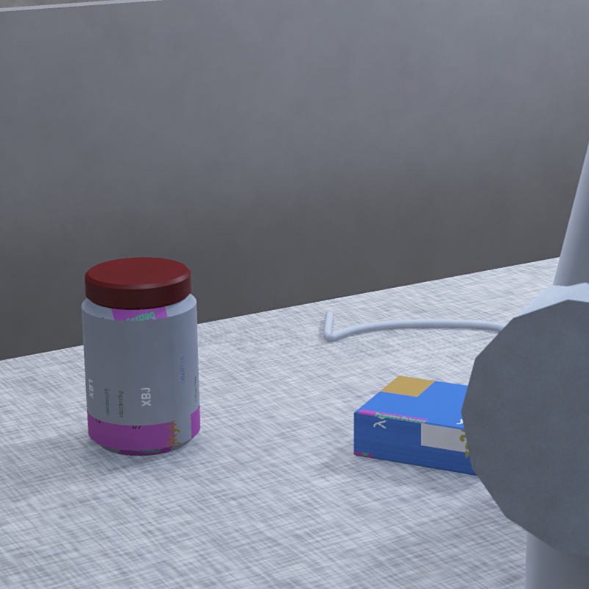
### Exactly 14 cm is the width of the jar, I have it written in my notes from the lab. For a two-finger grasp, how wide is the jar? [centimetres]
14 cm

